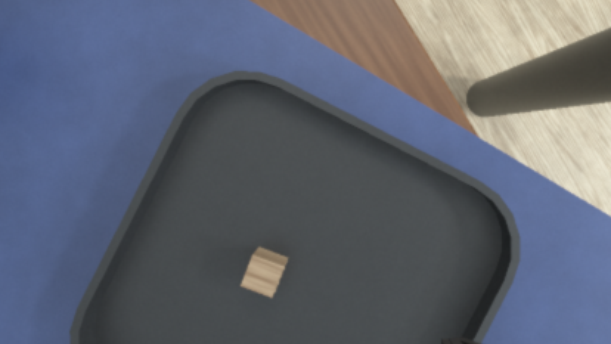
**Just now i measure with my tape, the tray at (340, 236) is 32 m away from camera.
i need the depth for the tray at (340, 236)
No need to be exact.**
About 32 cm, going by the photo. Is 32 m a typo?

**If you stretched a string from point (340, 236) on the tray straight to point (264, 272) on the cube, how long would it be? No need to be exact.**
5 cm

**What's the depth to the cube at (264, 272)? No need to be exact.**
31 cm

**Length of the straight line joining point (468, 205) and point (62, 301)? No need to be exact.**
28 cm

